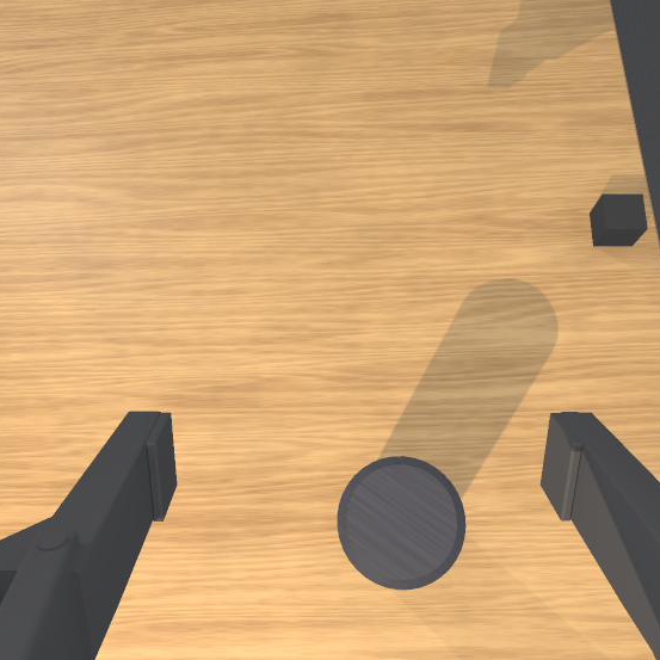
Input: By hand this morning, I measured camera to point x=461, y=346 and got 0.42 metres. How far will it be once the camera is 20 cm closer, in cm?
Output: 22 cm
